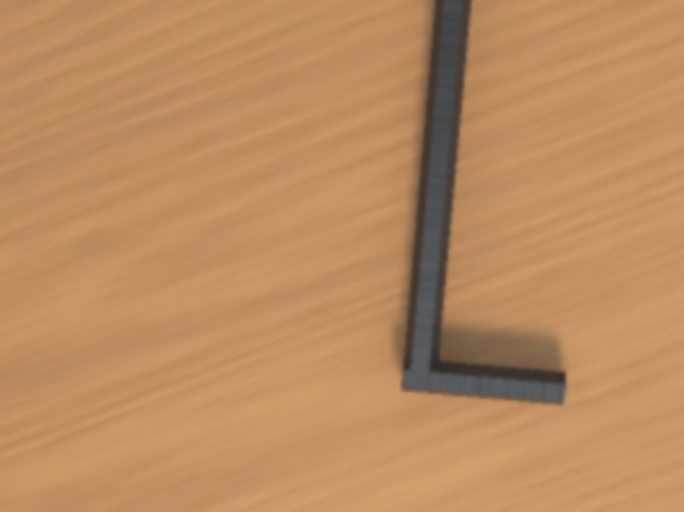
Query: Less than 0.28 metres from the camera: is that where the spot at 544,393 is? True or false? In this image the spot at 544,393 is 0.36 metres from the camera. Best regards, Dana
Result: False.
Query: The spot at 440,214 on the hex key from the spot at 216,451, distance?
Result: 0.08 metres.
